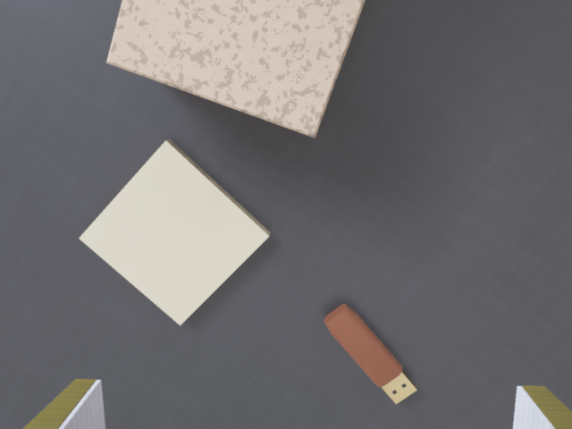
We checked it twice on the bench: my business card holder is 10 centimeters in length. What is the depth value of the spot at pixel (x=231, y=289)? 22.1 centimeters from the camera.
